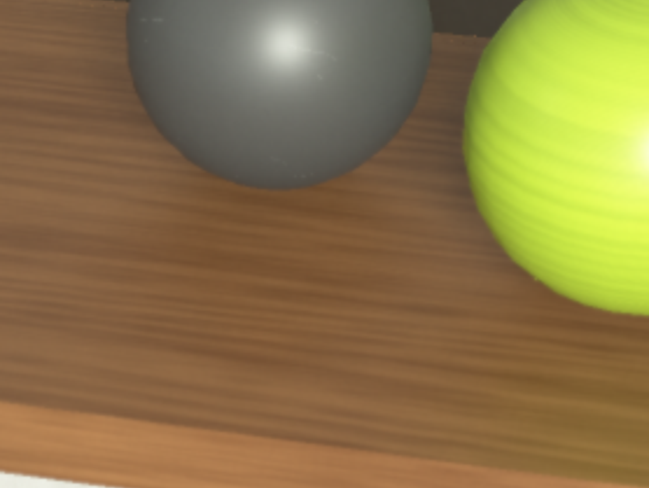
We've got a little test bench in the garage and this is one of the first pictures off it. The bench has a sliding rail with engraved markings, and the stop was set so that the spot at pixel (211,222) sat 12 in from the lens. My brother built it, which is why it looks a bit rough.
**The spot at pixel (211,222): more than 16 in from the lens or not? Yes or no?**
No

